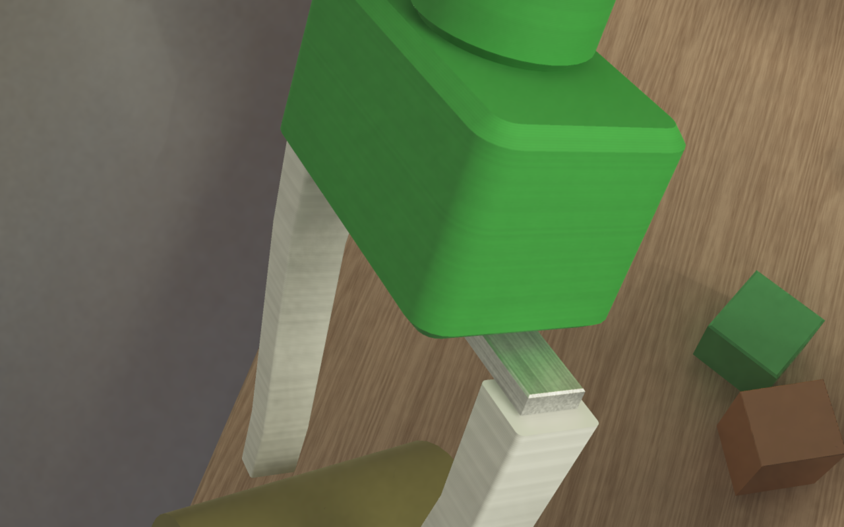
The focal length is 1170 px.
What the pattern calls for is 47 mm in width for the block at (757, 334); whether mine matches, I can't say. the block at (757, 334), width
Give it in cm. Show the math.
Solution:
Depth ≈ 62.6 cm
Endpoints: (722, 309), (791, 362)
Apparent size = √((791 − 722)² + (362 − 309)²) = 87 px
True size = depth × apparent size ÷ focal length = 62.6 × 87 ÷ 1170 = 4.7 cm
